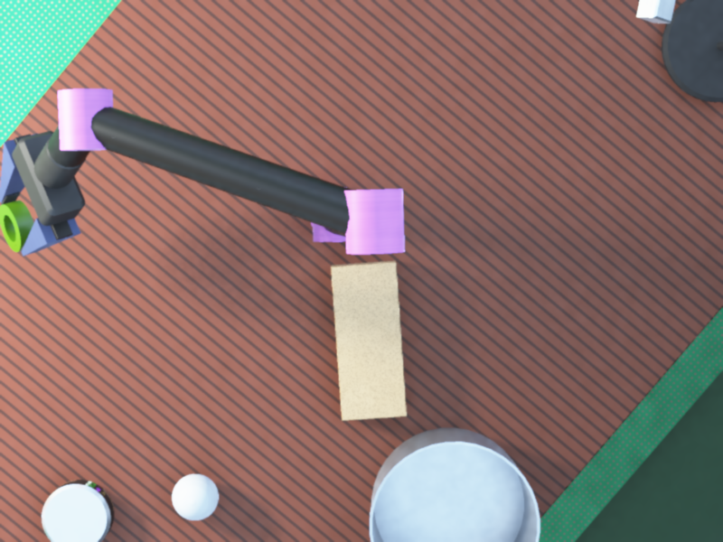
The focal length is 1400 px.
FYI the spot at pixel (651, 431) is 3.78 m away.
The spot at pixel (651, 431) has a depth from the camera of 3.78 m.
